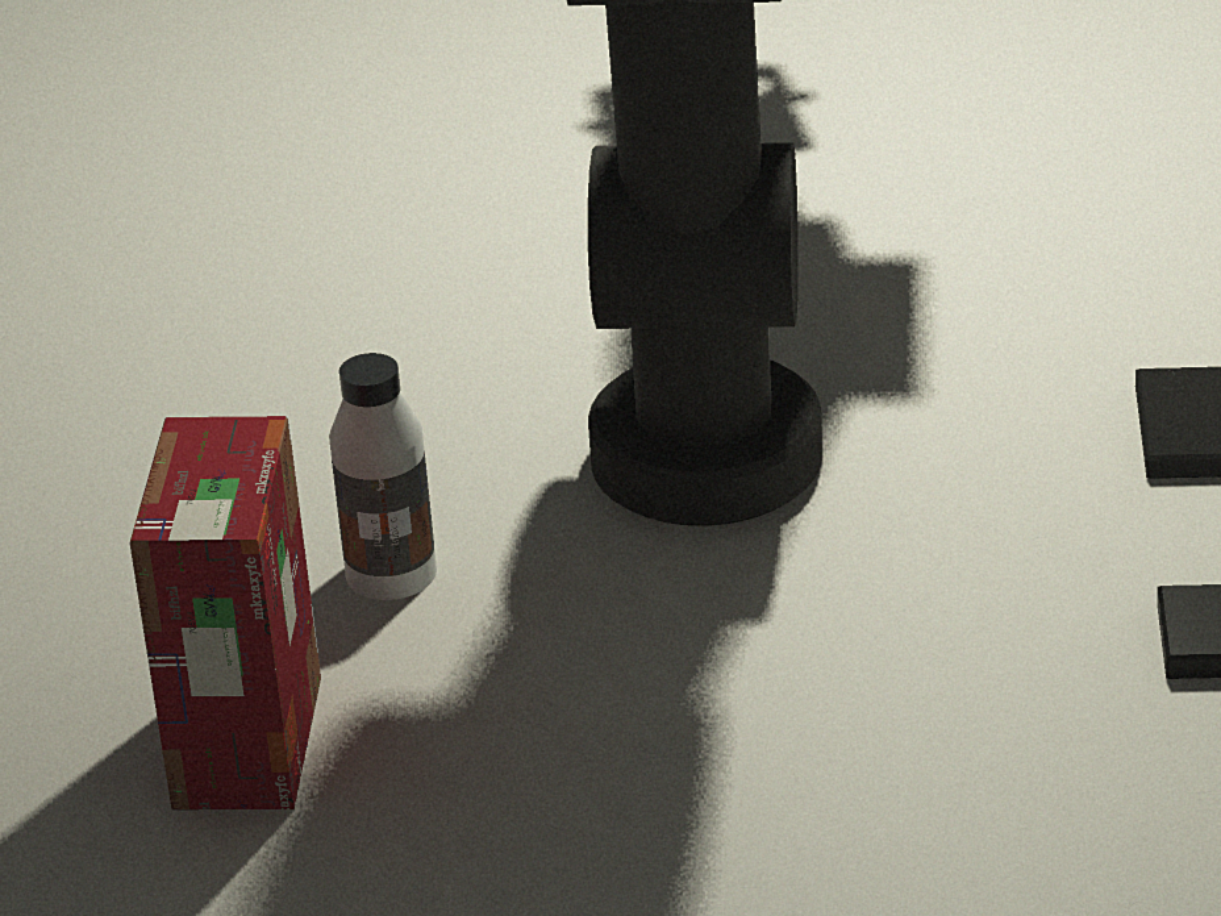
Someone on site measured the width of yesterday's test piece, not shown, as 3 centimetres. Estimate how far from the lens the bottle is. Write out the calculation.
Physical size ≈ 4.6 cm
Opposite edges: (335, 481), (425, 471)
Size in the image = √((425 - 335)² + (481 - 471)²) = 91 px
Focal length ≈ 3920 px
Distance = focal length × physical size / size in the image = 3920 × 4.6 / 91 = 198.2 cm
